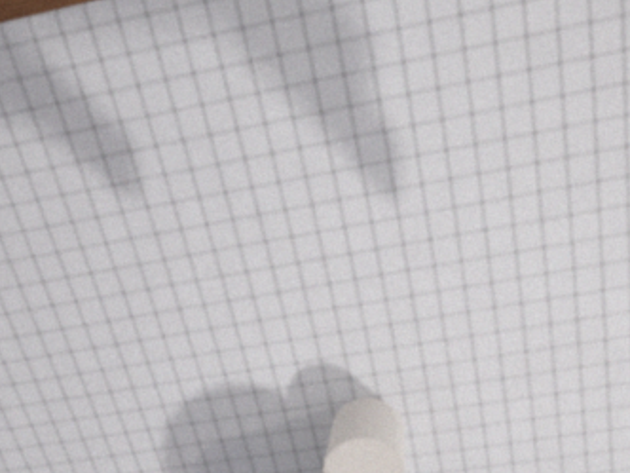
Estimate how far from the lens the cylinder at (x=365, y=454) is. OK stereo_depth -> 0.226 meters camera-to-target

The cylinder at (x=365, y=454) sits 0.226 meters from the camera.

